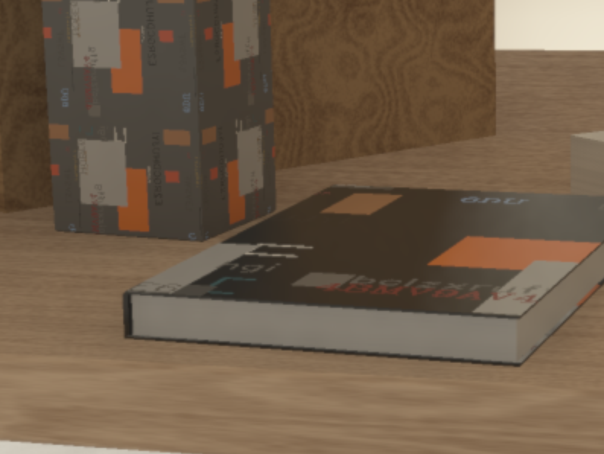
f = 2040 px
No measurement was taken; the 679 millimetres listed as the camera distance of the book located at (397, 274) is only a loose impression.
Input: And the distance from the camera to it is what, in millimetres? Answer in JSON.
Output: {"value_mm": 693}
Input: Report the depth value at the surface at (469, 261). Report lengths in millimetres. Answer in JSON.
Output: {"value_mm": 710}
